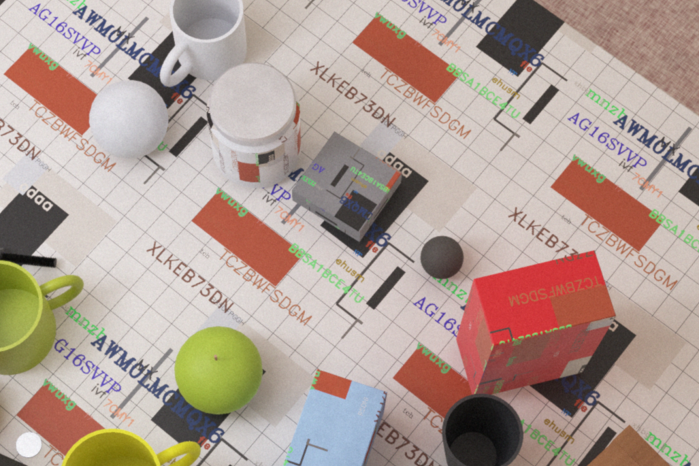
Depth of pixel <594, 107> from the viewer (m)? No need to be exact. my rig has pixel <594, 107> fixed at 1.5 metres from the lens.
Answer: 1.5 metres
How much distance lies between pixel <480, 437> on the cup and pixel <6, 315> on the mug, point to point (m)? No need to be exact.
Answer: Roughly 0.4 metres
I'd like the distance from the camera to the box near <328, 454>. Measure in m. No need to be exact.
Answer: Roughly 1.3 metres
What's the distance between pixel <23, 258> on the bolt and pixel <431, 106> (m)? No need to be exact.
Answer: Roughly 0.4 metres
